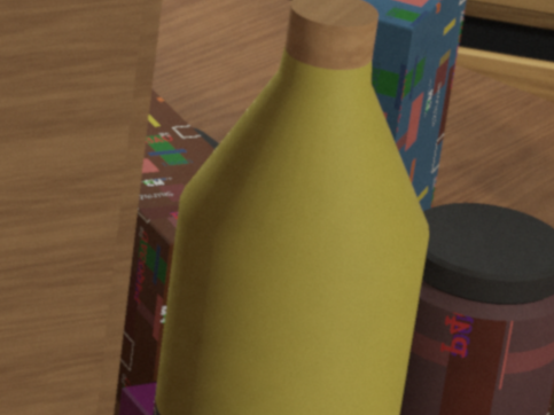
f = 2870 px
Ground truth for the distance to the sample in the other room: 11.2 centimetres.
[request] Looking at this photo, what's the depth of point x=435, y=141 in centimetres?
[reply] The depth of point x=435, y=141 is 148.1 centimetres.
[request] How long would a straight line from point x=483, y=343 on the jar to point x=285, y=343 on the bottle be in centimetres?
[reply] Taking depth into account, point x=483, y=343 on the jar and point x=285, y=343 on the bottle are 30.9 centimetres apart.
